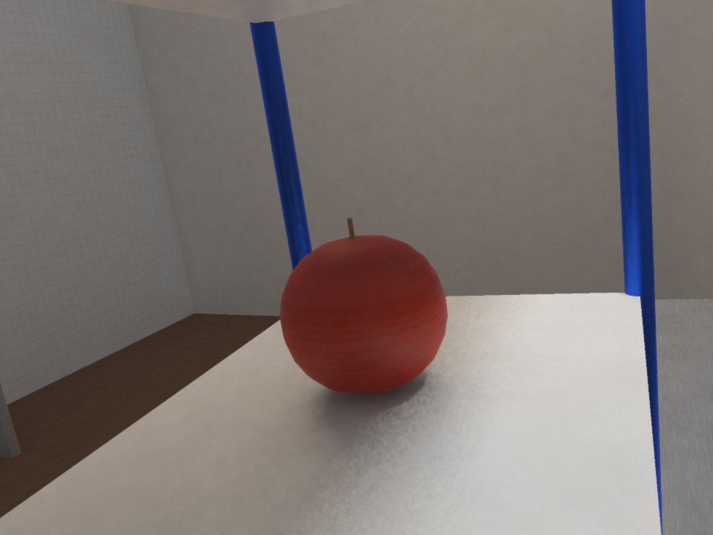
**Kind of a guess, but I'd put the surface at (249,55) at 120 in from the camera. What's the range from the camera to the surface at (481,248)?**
approx. 131.4 in

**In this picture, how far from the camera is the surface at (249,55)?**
approx. 145.2 in

